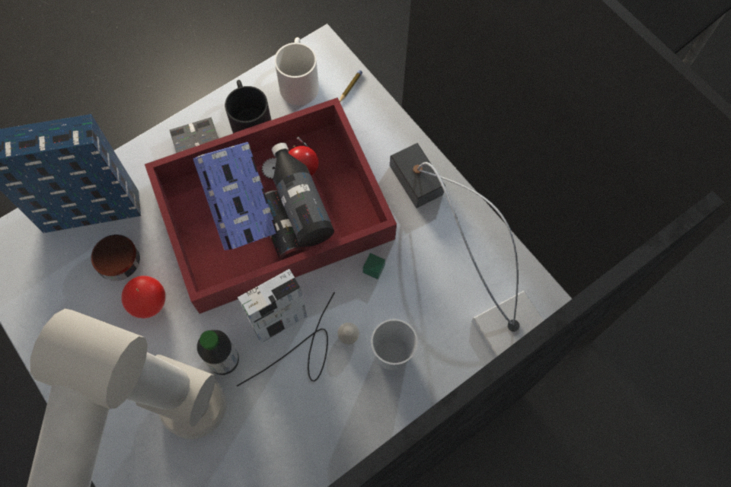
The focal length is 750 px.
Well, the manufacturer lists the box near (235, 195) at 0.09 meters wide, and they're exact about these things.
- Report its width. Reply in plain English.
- 0.09 meters
